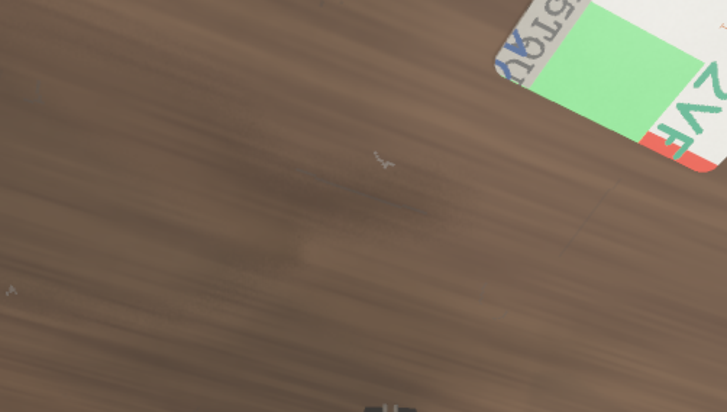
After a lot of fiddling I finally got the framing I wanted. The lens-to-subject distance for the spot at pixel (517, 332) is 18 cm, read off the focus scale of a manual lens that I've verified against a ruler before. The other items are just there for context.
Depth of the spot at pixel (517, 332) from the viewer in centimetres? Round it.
It's 18 cm, as stated.
